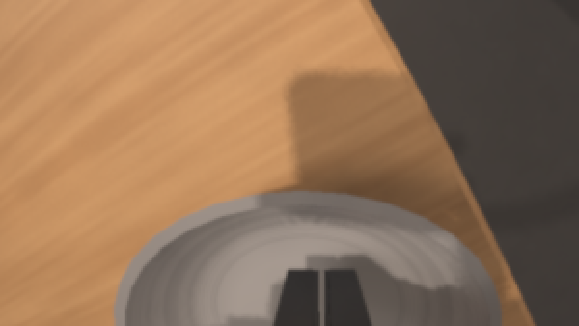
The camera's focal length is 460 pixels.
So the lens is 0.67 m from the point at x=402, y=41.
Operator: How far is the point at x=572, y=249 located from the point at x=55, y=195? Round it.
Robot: 0.98 m
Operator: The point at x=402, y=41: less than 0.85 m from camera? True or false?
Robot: true
